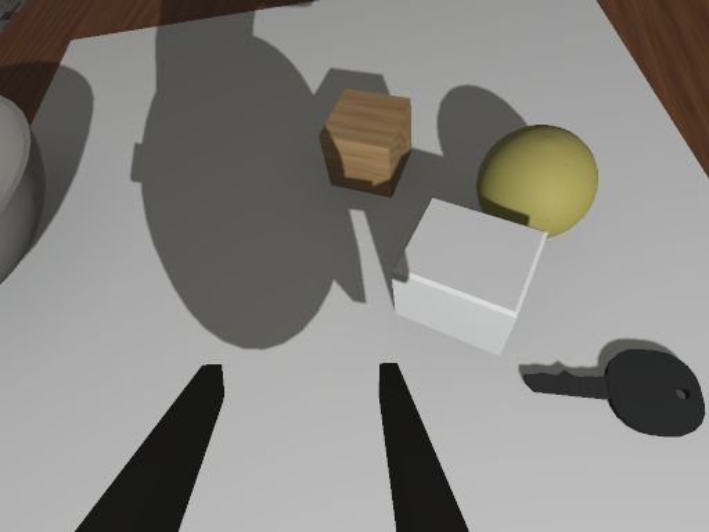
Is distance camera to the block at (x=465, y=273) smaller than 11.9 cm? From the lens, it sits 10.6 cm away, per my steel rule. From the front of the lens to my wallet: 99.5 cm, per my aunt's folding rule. yep
